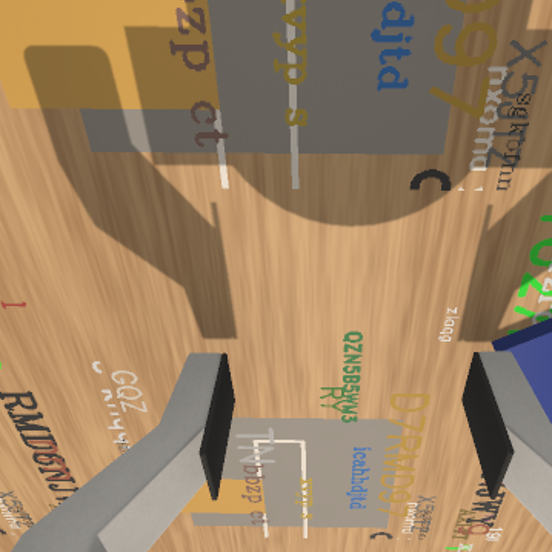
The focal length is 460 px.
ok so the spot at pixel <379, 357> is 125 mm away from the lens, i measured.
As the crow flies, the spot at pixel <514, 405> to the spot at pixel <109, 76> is 103 mm.
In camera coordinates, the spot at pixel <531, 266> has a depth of 103 mm.
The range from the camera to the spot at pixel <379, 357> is 125 mm.
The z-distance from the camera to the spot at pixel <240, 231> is 105 mm.
